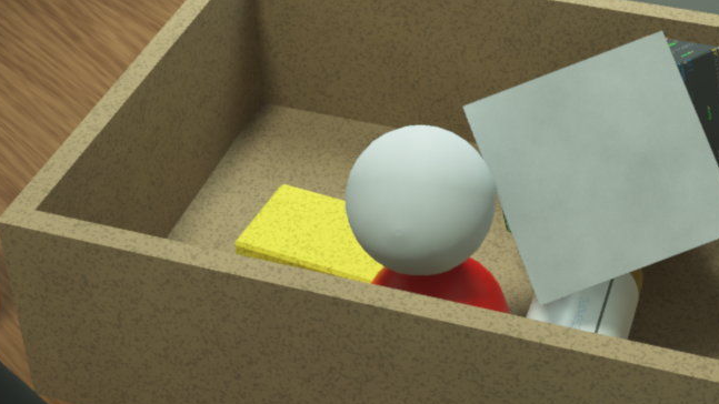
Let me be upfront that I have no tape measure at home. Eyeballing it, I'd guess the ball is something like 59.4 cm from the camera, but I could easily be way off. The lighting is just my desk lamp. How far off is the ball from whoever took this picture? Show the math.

Physical span ≈ 7.2 cm
Opposite edges: (346, 200), (495, 200)
Span in the image = 495 − 346 = 149 px
Focal length ≈ 1420 px
Distance from the camera = focal length × physical span / span in the image = 1420 × 7.2 / 149 = 68.6 cm
